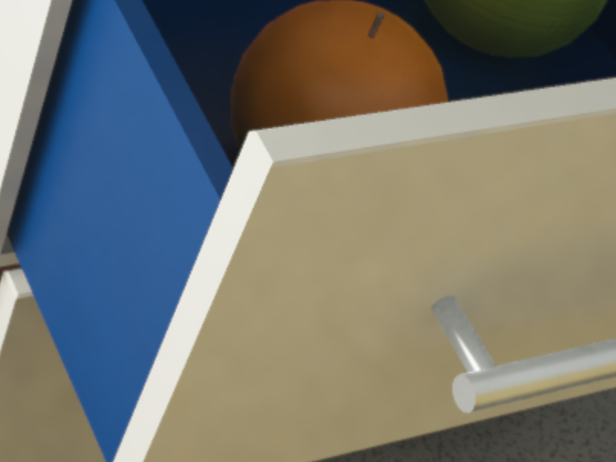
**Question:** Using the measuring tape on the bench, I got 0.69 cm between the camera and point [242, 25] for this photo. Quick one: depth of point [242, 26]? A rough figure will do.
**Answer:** 0.69 metres

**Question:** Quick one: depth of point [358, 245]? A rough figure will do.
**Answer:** 0.47 metres

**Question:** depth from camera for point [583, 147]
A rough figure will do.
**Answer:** 0.48 metres

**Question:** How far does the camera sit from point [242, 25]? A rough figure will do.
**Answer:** Roughly 0.69 metres. The 0.69 cm figure must have the wrong number or unit.

